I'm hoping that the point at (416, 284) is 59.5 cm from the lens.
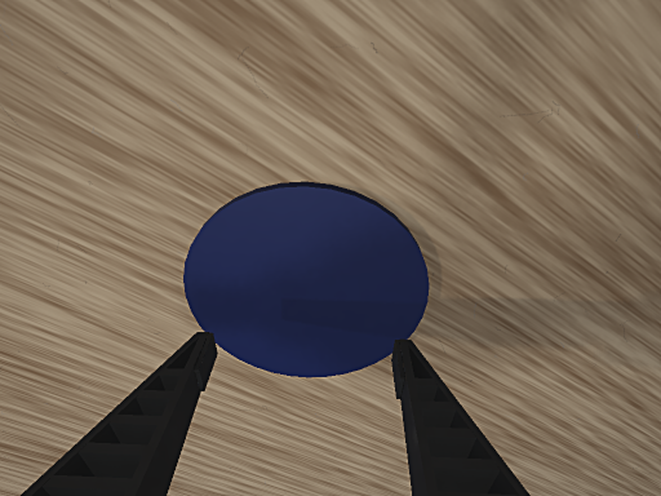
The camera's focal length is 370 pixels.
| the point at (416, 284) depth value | 13.9 cm |
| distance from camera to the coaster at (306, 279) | 13.8 cm |
